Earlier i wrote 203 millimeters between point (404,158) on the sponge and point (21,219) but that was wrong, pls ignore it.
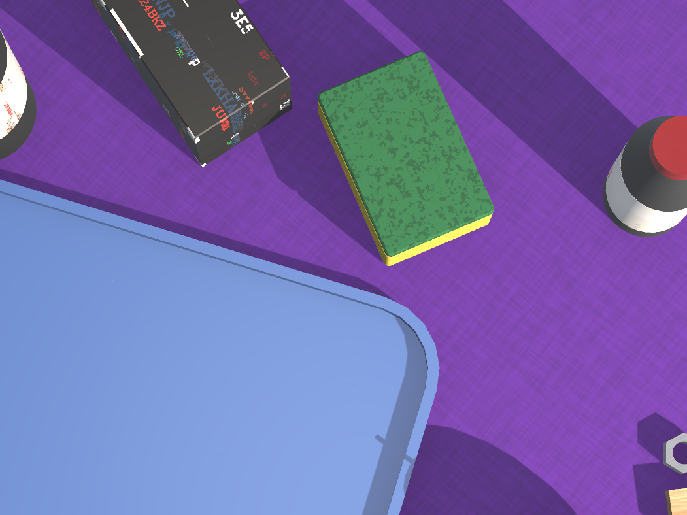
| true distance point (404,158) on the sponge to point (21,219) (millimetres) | 214 |
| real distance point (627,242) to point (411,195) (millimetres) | 127 |
